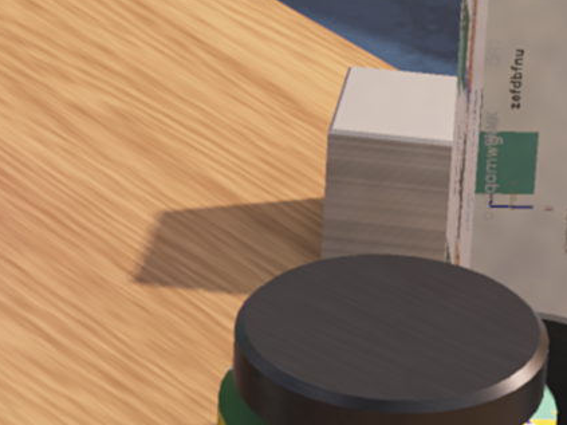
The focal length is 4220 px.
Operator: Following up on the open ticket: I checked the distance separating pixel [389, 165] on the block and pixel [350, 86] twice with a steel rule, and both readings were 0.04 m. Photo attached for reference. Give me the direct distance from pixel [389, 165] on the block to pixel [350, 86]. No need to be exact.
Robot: 0.04 m.
